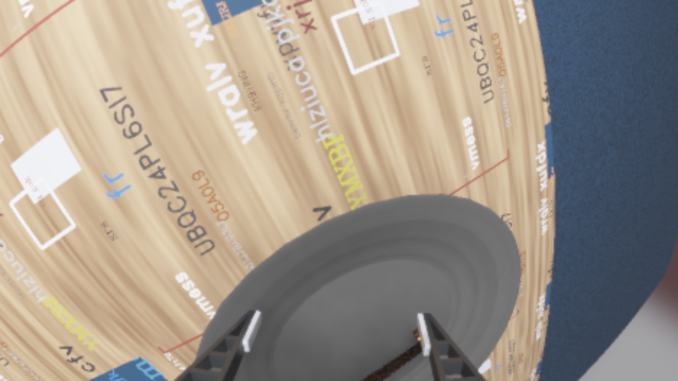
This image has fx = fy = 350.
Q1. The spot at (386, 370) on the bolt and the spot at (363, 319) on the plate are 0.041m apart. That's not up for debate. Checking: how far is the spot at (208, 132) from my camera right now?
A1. 0.123m

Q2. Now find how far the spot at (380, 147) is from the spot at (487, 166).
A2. 0.07m

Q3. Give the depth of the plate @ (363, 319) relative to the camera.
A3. 0.182m

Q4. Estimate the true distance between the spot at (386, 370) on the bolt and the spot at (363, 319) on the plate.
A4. 0.041m

